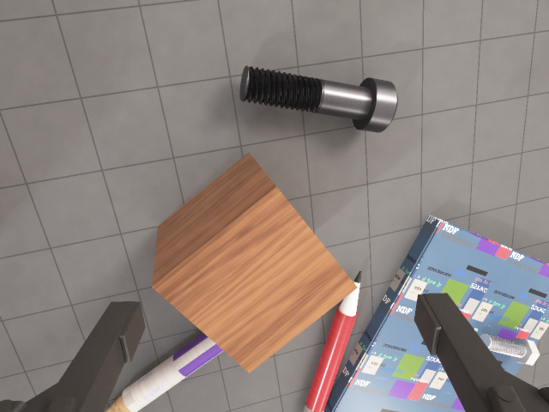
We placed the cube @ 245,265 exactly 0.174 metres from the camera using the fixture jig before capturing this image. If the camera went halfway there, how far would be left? 0.087 metres.
